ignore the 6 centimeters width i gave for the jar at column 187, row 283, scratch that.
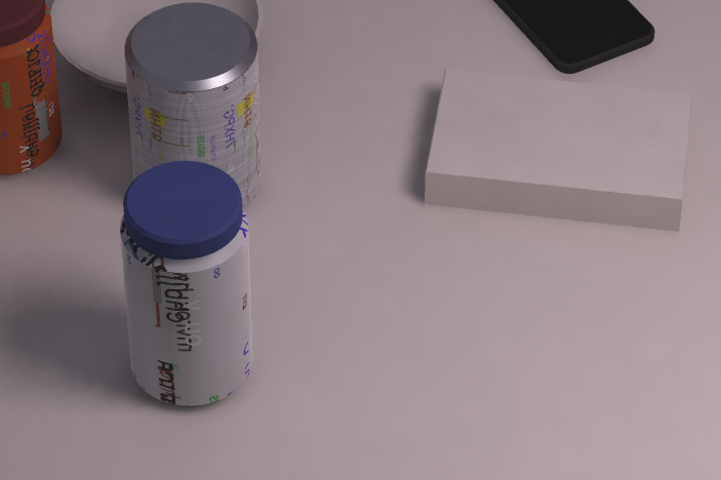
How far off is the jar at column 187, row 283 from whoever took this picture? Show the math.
Real size ≈ 6.5 cm
Opposite edges: (124, 287), (249, 279)
Apparent size = sqrt((249 - 124)^2 + (287 - 279)^2) = 125 px
Focal length ≈ 2820 px
Distance = focal length * real size / apparent size = 2820 * 6.5 / 125 = 146.6 cm
